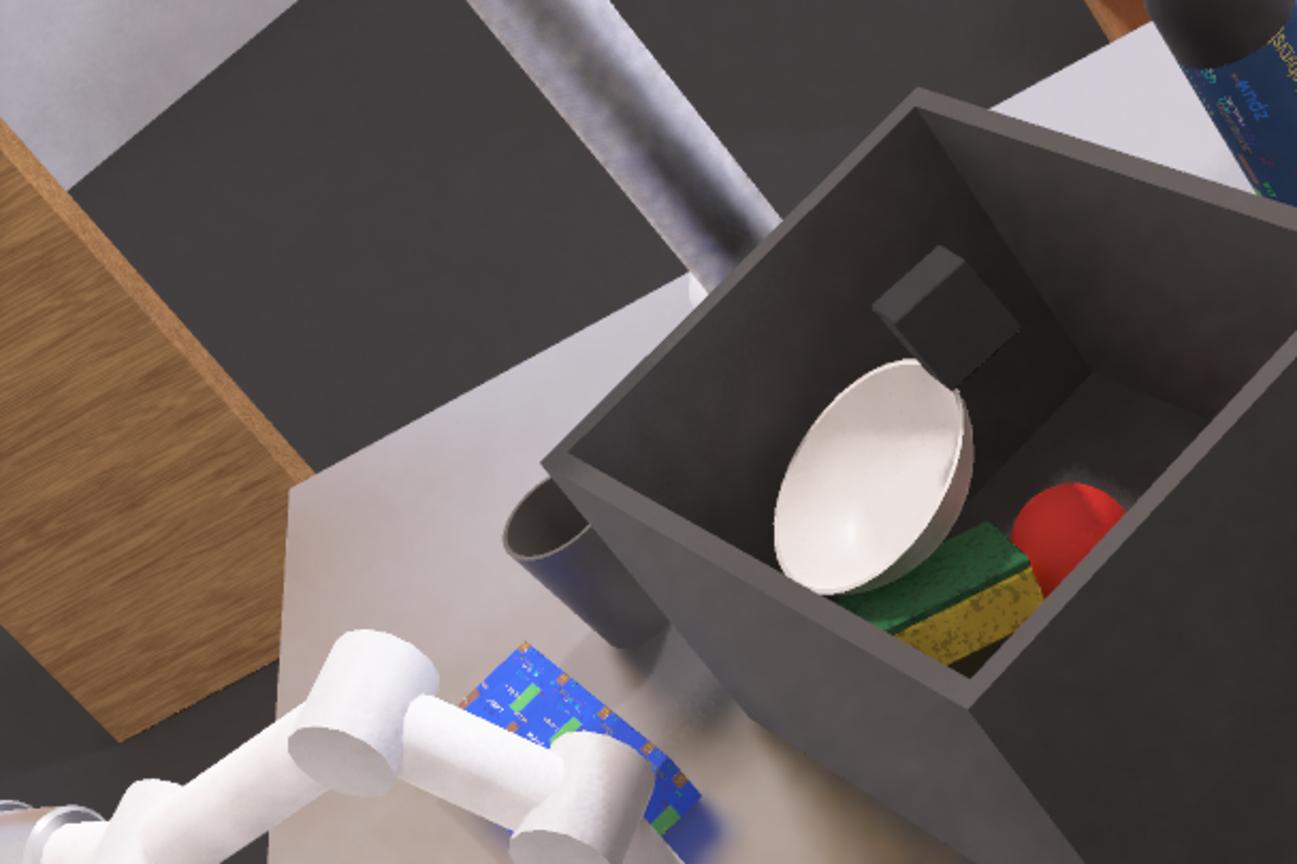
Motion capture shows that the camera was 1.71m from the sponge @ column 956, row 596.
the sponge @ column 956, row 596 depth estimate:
1.71m
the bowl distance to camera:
1.8m
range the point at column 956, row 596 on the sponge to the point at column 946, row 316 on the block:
0.15m
